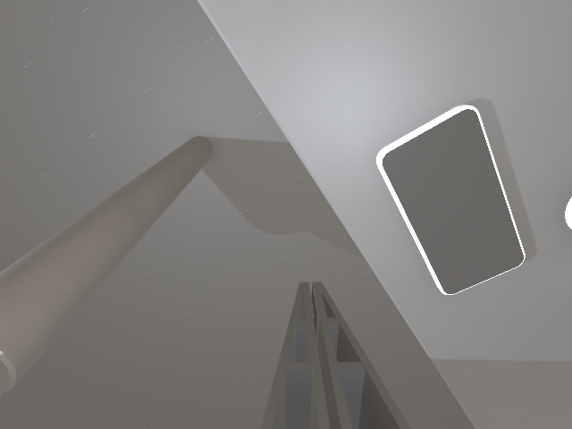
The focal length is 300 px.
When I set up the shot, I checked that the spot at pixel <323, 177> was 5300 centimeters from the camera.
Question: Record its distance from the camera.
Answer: 5300 centimeters can't be right. It looks like about 21.6 centimeters.

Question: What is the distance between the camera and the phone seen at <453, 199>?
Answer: It's roughly 21.5 centimeters from the lens.

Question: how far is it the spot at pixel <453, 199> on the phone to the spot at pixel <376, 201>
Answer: Close to 5.3 centimeters.

